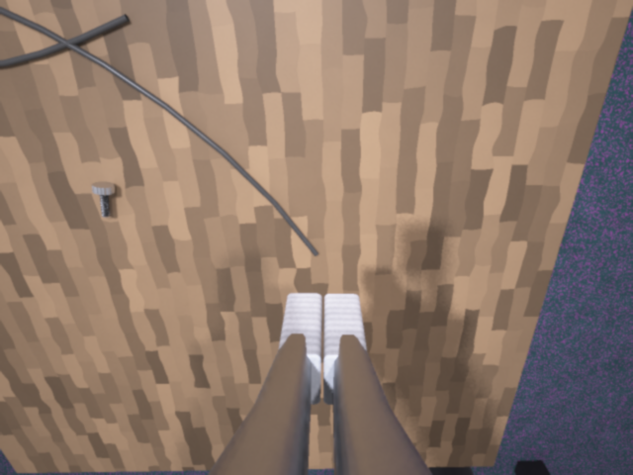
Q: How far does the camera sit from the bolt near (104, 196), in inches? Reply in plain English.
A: Roughly 10.2 inches from the viewpoint.
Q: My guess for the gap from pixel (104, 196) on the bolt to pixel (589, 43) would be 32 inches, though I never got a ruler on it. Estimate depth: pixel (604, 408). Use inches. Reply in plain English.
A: I'd estimate 58.7 inches.
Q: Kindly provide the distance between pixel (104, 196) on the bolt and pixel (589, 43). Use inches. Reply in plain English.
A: Close to 13.6 inches.
